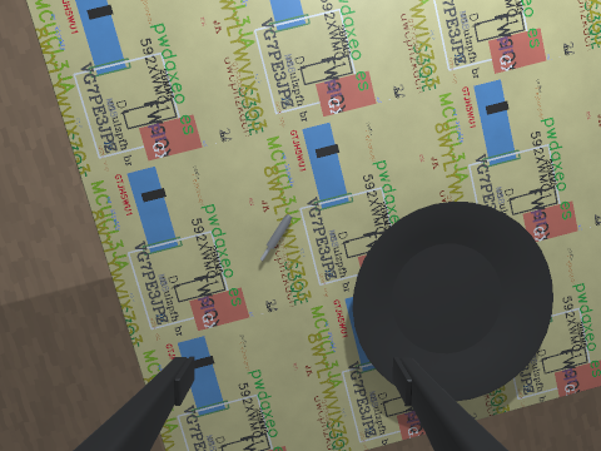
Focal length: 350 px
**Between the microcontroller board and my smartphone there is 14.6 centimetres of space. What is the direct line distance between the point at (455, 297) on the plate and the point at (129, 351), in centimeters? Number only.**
133.5

